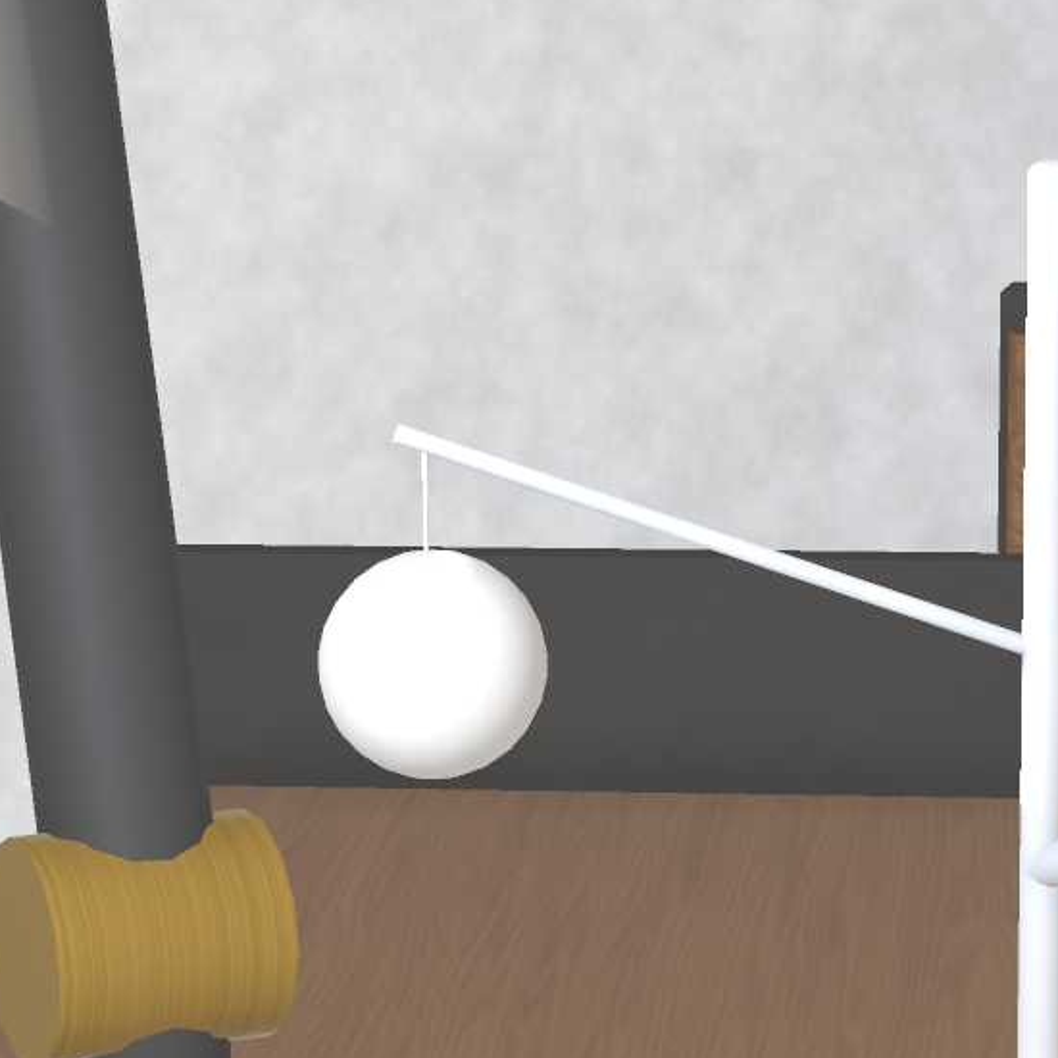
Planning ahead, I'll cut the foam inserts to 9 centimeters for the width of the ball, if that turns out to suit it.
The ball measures 6 centimeters across.
